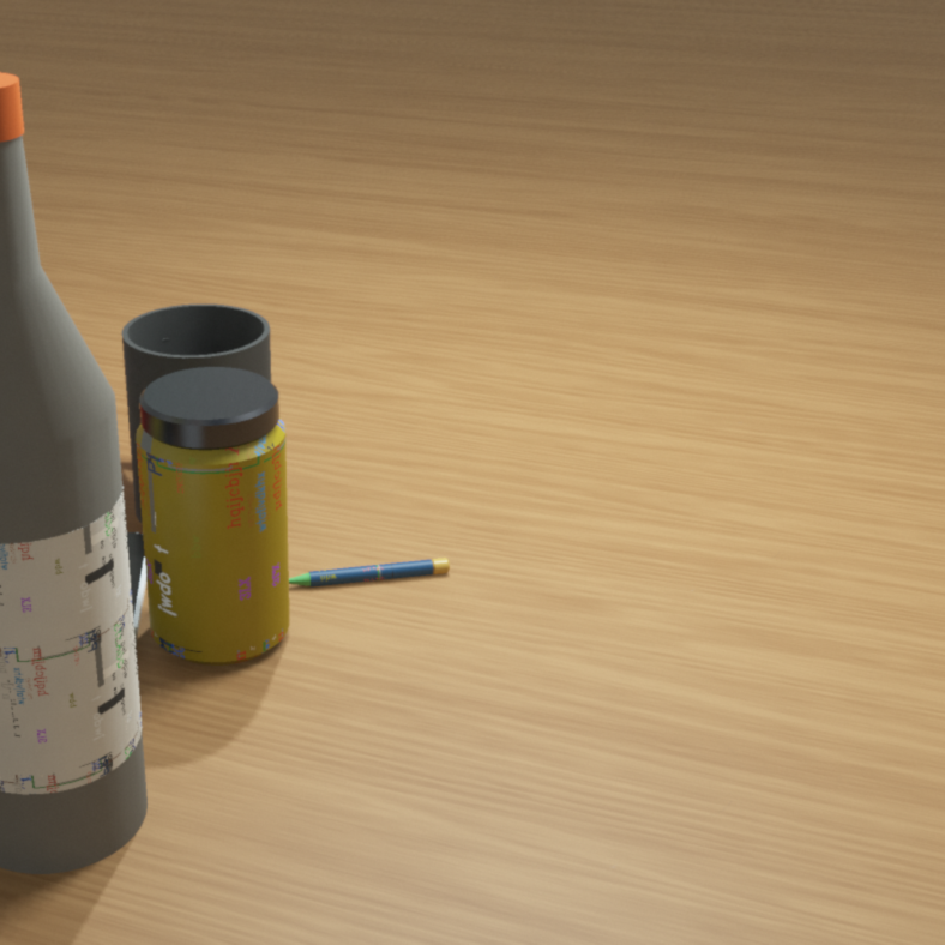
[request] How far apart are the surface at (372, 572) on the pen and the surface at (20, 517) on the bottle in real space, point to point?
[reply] 0.296m.
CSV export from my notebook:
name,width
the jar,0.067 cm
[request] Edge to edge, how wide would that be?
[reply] Roughly 0.067m. The 0.067 cm figure must have the wrong number or unit.
